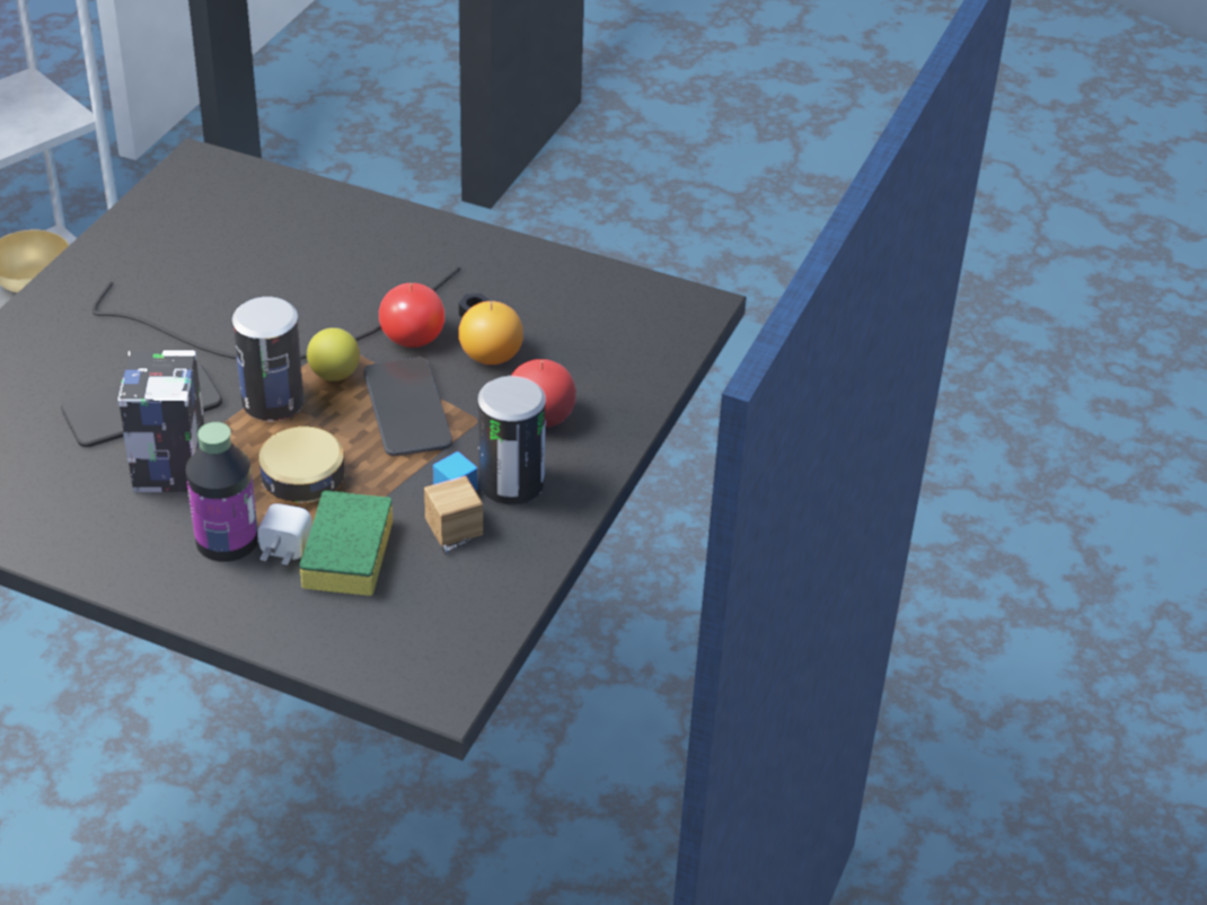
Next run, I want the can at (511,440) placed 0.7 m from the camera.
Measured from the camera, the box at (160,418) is 1.98 m away.
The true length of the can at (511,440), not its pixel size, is 0.13 m.
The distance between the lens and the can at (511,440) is 1.97 m.
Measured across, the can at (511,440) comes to 0.06 m.
